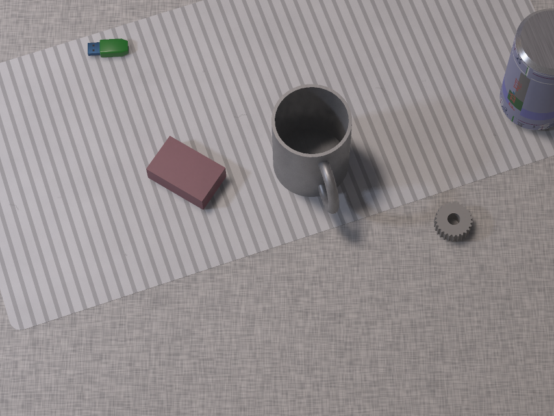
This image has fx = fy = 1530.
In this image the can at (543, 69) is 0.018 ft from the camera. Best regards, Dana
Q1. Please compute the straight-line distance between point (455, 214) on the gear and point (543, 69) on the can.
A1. 0.5 ft

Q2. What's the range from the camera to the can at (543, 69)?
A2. Roughly 4.4 ft. The 0.018 ft figure must have the wrong number or unit.

